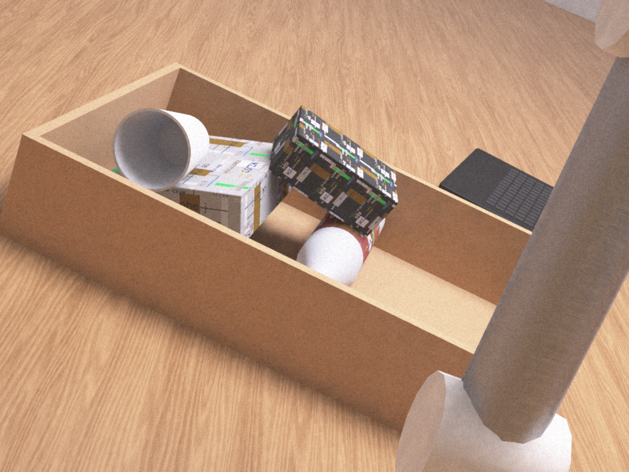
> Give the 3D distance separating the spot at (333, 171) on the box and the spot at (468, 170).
About 687 millimeters.
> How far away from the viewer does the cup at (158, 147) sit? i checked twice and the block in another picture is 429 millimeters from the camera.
It's about 1088 millimeters away.
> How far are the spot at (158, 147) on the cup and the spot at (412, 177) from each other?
About 364 millimeters.
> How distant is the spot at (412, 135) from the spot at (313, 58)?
It's about 345 millimeters.
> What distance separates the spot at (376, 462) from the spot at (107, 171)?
Around 396 millimeters, point to point.
